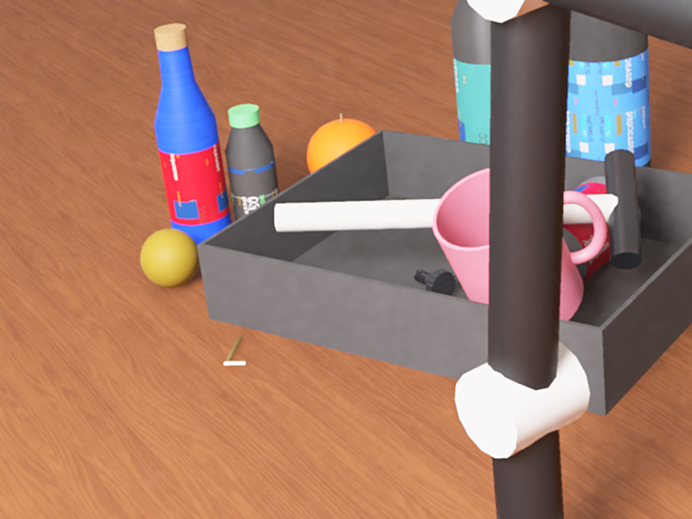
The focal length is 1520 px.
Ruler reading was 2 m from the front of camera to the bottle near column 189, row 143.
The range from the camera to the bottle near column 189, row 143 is 2 m.
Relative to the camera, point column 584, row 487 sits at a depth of 1.499 m.
